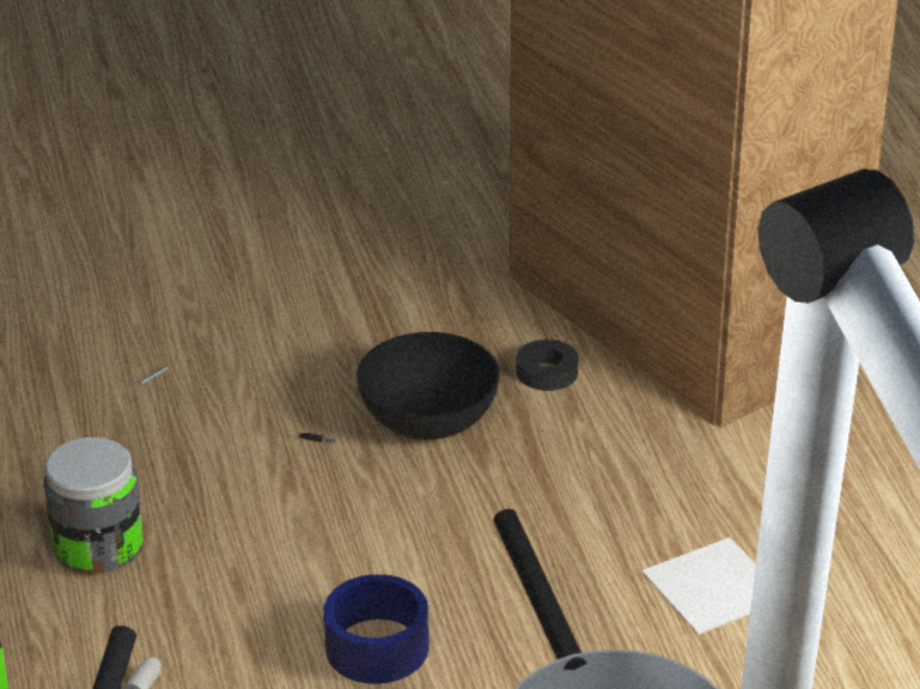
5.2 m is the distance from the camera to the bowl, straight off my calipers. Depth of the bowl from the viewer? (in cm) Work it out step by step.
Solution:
Distance = 520.0 cm (from the question)
So the depth is 520.0 cm.
